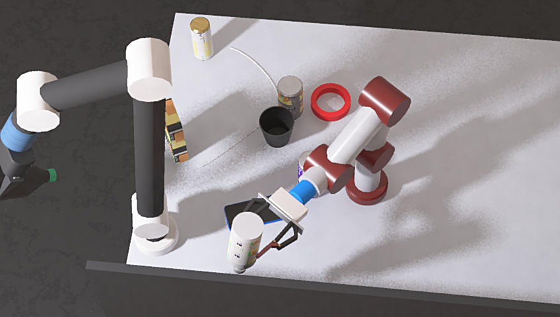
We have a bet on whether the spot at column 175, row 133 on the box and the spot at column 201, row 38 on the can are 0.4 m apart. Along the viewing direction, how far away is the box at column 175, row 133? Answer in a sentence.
It's roughly 2.72 m from the lens.

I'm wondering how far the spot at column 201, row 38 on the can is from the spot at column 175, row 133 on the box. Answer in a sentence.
My estimate is 0.32 m.

